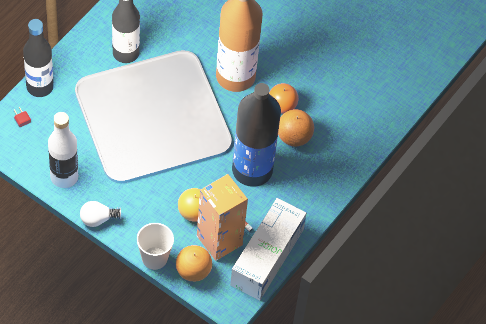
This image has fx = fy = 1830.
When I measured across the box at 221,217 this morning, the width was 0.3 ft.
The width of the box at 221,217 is 0.3 ft.
